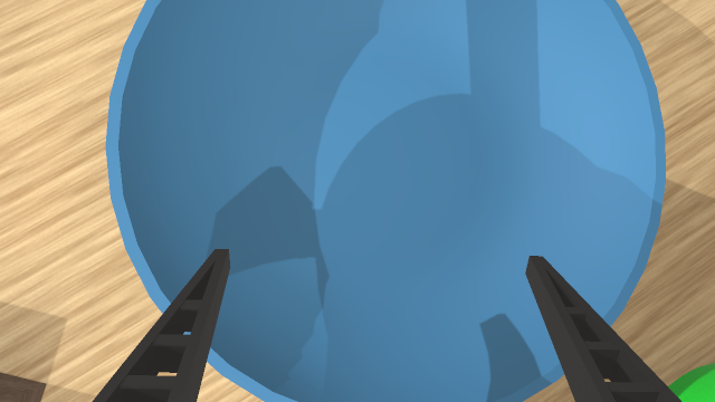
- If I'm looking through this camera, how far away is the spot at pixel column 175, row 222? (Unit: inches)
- 6.2 inches
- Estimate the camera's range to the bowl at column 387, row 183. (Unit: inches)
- 7.1 inches
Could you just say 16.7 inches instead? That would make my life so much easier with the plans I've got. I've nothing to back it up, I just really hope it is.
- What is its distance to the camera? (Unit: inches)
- 7.1 inches
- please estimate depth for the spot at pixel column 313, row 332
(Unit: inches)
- 6.5 inches
